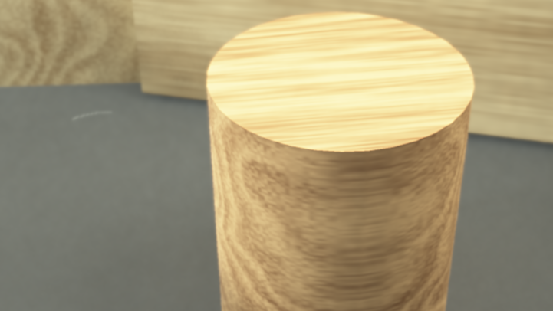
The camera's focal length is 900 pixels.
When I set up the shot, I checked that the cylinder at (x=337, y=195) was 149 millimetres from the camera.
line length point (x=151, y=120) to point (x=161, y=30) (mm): 27
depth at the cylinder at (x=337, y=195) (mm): 149
